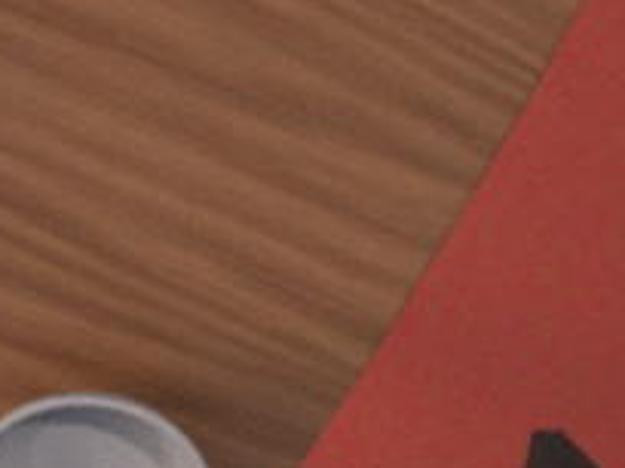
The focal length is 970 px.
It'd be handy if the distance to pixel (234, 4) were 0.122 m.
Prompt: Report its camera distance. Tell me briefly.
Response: 0.26 m or so.

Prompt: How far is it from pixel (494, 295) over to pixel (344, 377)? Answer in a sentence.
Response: My estimate is 1.032 m.

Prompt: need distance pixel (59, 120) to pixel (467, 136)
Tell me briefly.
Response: Around 0.119 m, point to point.

